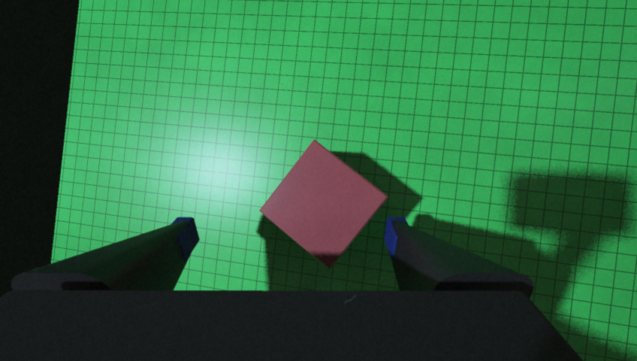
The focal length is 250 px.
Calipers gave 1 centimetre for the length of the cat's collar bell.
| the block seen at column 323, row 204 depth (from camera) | 11.3 centimetres |
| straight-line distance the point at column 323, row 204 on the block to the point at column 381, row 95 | 8 centimetres |
